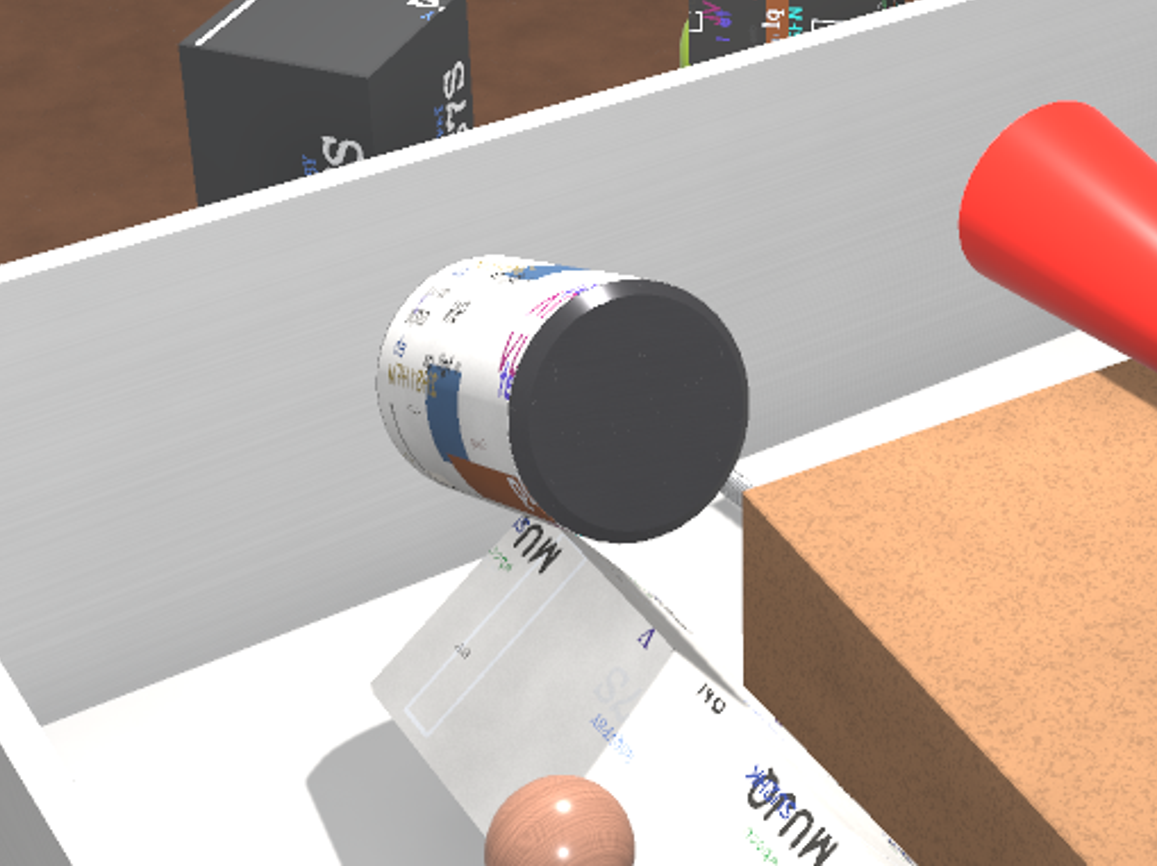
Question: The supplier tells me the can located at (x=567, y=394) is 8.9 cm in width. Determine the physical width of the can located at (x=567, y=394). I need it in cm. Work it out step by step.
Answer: True span: about 8.9 cm (from the question)
So the width is 8.9 cm.
